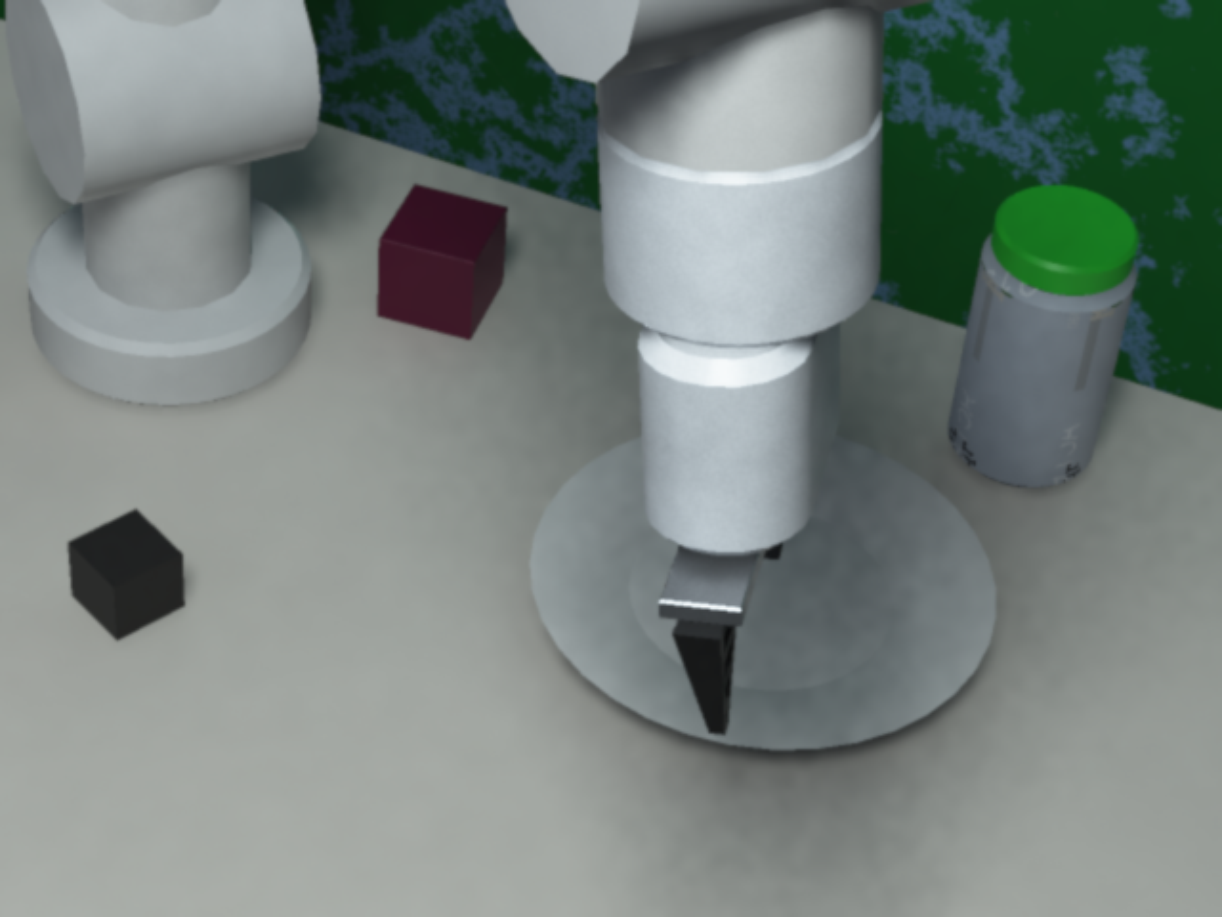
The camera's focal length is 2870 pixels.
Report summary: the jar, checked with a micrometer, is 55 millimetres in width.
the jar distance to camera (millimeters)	1022
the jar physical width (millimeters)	55
